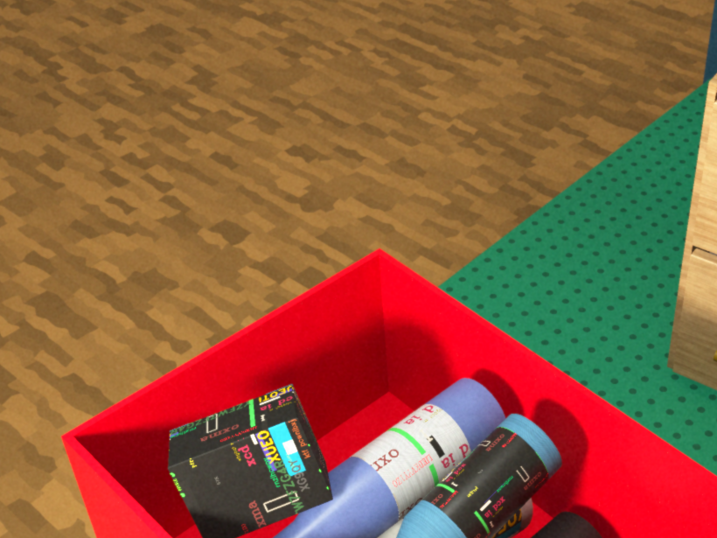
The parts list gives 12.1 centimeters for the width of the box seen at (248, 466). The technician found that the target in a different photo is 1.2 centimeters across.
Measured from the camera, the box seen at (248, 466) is 98 centimeters away.
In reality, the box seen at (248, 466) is 12.1 centimeters wide.
